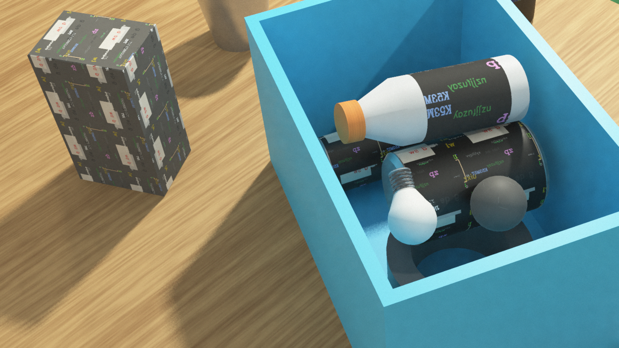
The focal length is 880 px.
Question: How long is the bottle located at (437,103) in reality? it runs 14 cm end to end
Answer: 14 cm

